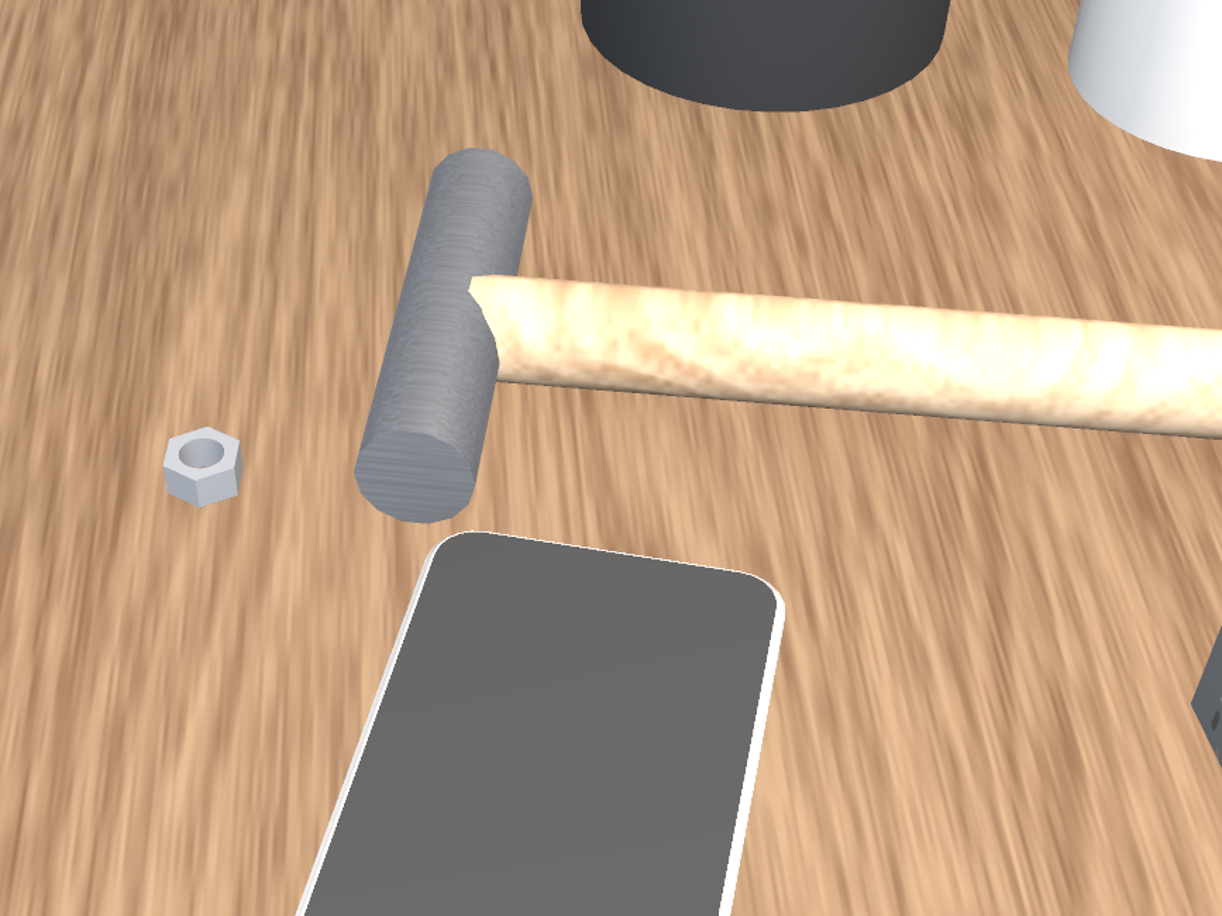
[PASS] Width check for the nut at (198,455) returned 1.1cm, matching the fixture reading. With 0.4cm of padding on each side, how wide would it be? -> 1.9cm.
